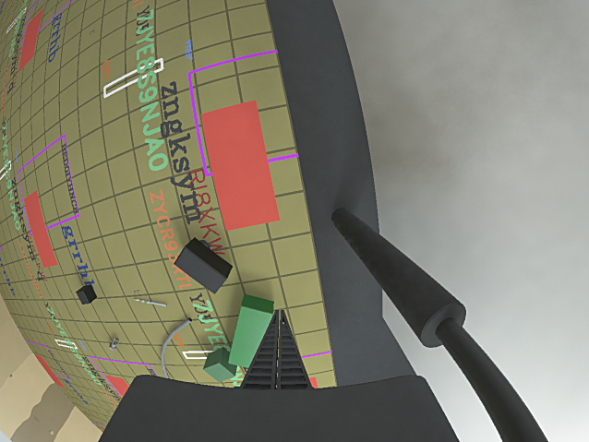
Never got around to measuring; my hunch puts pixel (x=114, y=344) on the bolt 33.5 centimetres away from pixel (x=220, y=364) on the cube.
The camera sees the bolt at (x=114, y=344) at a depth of 29.1 centimetres.
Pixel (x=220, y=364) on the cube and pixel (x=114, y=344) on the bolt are 21.4 centimetres apart.
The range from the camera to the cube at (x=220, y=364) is 27.2 centimetres.
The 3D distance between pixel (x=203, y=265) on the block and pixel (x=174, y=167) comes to 11.3 centimetres.
